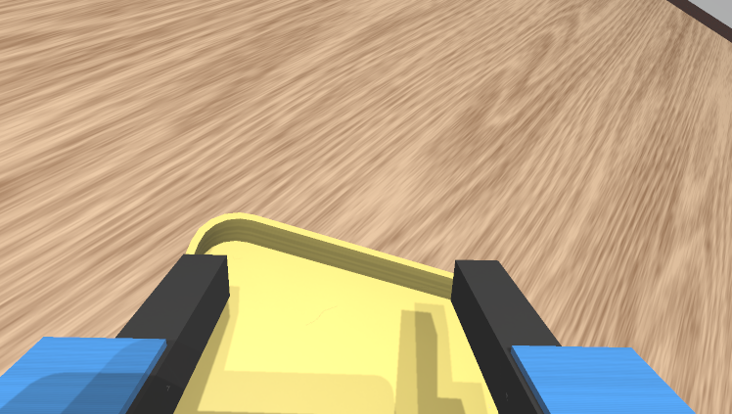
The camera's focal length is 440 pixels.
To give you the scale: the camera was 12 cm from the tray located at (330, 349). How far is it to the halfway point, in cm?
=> That would be 6 cm.
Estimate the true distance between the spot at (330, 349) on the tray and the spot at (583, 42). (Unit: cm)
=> Straight line: 27.4 cm.
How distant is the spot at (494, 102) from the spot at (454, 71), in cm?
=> It comes to 2.5 cm.
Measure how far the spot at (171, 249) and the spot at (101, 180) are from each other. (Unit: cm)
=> 3.1 cm
